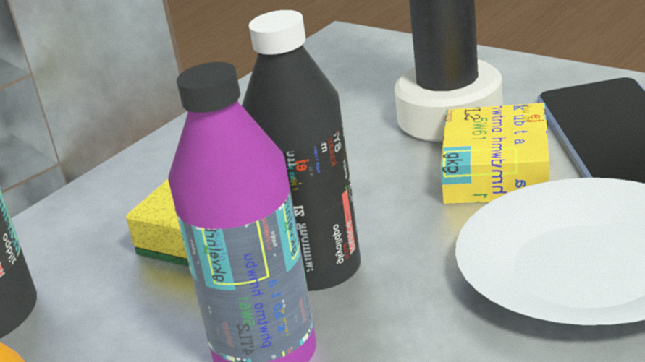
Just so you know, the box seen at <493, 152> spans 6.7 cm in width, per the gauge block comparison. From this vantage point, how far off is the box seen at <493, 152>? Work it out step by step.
Actual span ≈ 6.7 cm (given)
Edge pixels: (441, 157), (547, 150)
Span in the image = √((547 − 441)² + (157 − 150)²) = 106 px
Focal length ≈ 1030 px
Depth = focal length × actual span / span in the image = 1030 × 6.7 / 106 = 65.1 cm
